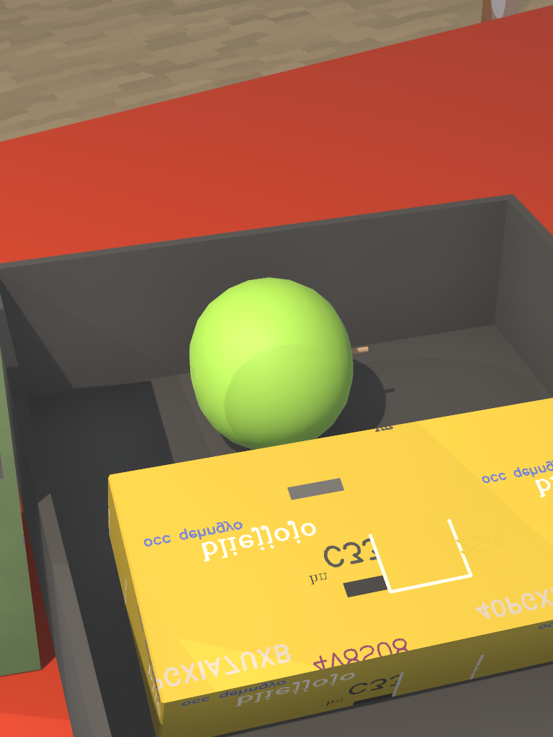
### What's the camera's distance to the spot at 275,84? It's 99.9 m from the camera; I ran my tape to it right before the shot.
About 99.9 cm, going by the photo. Is 99.9 m a typo?

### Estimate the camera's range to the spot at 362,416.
65.8 cm

